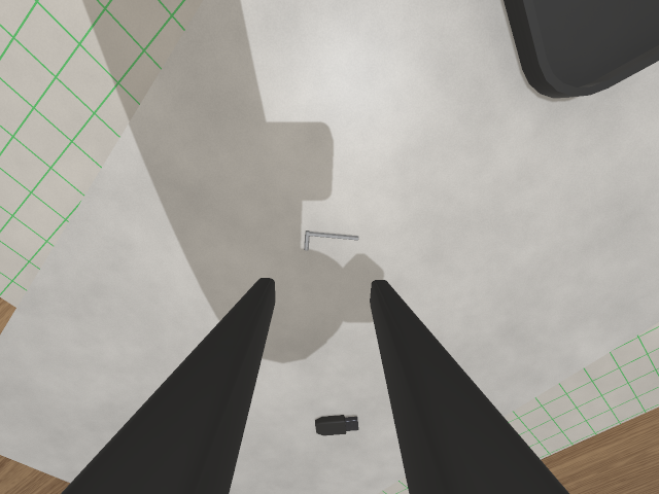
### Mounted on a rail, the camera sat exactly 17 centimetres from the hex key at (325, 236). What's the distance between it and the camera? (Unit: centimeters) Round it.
17

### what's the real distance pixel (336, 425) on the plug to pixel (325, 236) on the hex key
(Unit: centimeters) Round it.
16

